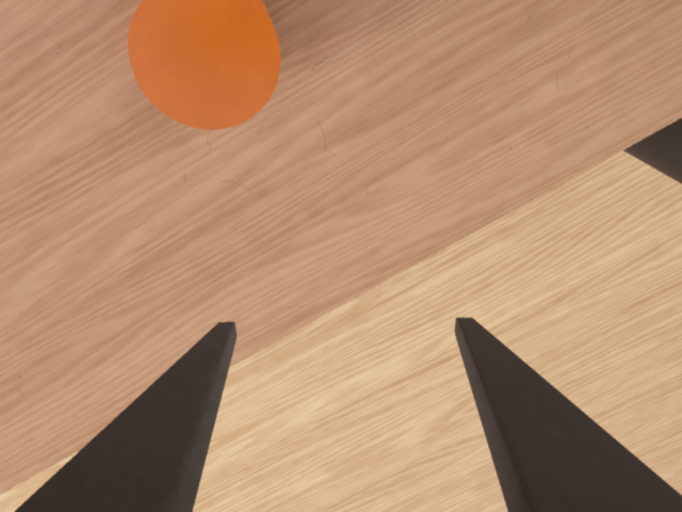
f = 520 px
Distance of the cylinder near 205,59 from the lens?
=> 171 mm
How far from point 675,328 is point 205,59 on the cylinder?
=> 1441 mm
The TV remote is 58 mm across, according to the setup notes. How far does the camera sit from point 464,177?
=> 266 mm
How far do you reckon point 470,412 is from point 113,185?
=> 1249 mm
